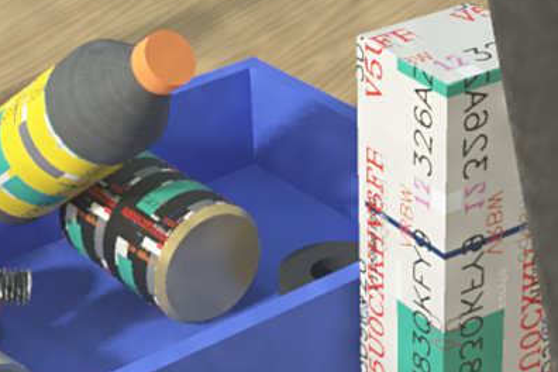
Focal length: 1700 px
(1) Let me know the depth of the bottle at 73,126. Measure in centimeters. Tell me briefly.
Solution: 88.1 cm.
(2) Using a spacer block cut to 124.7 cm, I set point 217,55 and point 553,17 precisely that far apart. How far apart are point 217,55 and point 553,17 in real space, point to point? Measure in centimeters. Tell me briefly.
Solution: I'll go with the given 124.7 cm.
